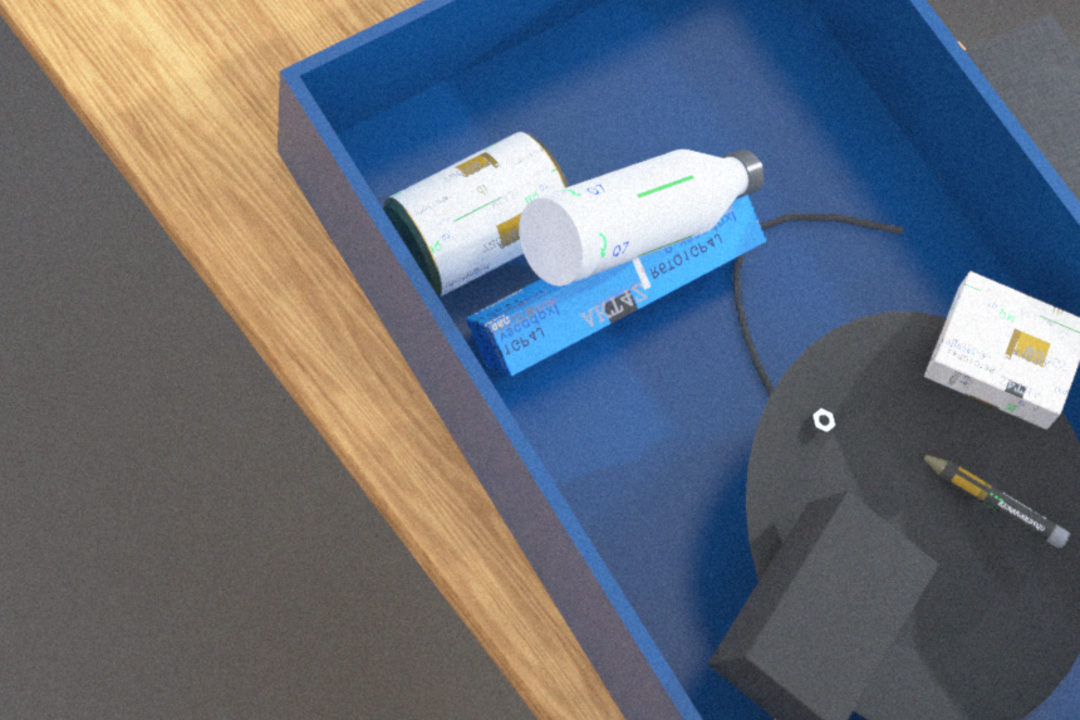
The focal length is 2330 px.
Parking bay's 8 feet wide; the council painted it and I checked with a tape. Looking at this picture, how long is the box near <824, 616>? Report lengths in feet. 0.4 feet
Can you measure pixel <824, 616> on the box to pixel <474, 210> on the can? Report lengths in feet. 1.1 feet
